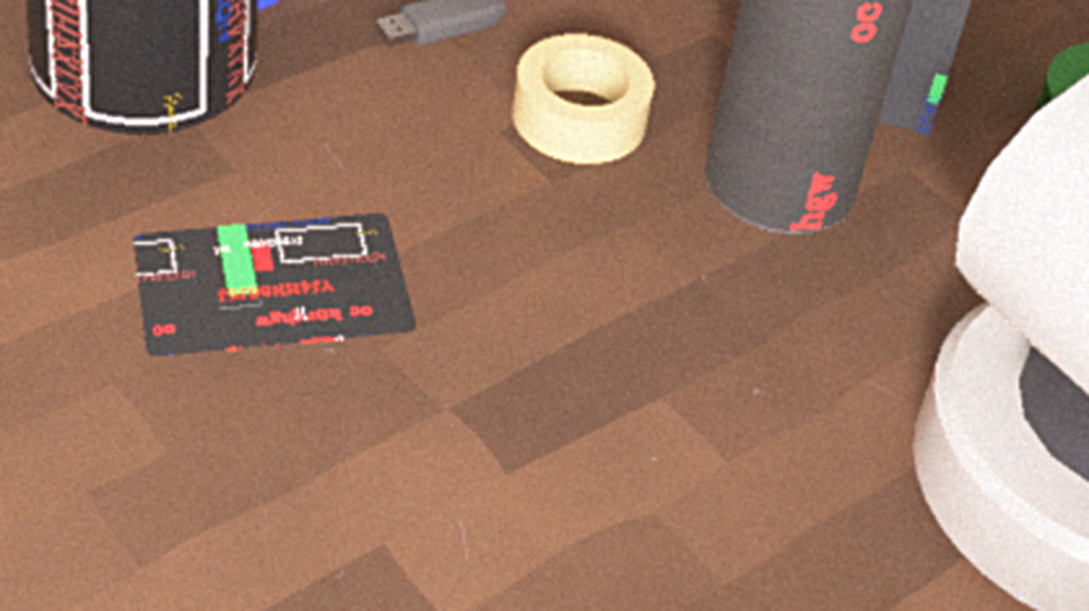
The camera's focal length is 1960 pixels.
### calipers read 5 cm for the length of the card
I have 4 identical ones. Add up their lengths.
20 cm

